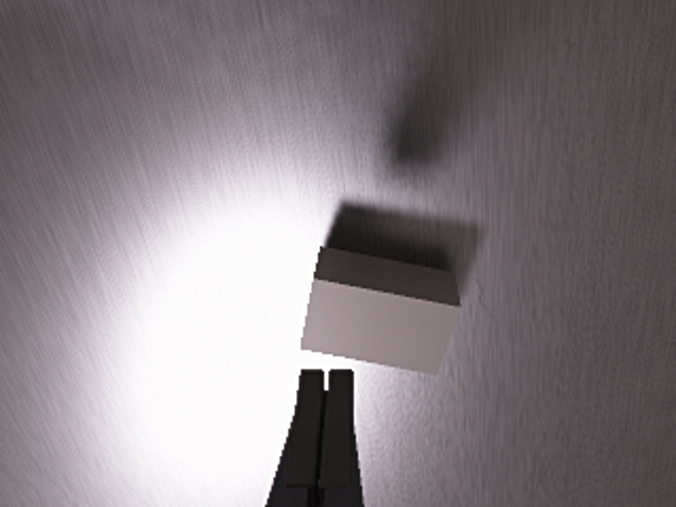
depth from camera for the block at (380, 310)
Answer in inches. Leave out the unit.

6.6

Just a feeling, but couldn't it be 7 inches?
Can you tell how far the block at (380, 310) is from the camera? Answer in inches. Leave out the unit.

6.6

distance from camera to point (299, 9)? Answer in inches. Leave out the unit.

5.6

